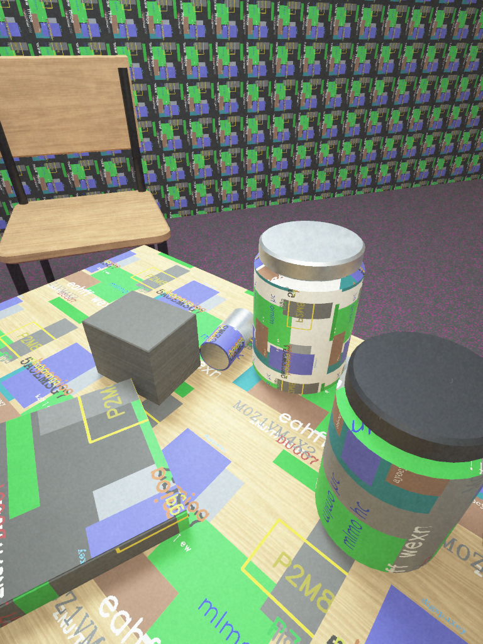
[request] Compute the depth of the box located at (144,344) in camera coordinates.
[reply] about 0.287 meters
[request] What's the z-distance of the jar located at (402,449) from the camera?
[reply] about 0.156 meters
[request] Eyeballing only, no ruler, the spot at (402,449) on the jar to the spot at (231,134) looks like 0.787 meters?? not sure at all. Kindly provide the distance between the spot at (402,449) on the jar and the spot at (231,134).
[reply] about 2.356 meters
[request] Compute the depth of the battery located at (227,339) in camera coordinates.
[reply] about 0.339 meters
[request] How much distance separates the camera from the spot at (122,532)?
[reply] about 0.214 meters
